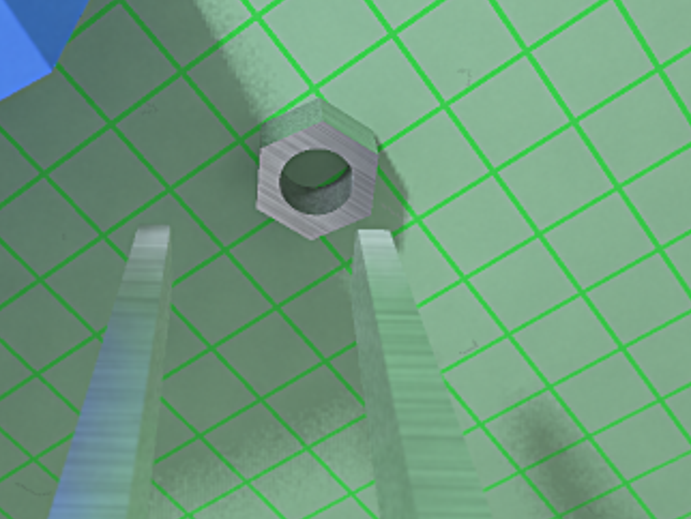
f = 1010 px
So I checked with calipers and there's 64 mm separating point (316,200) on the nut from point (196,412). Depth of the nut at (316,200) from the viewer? Depth: 199 mm.
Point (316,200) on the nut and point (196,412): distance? It comes to 64 mm.
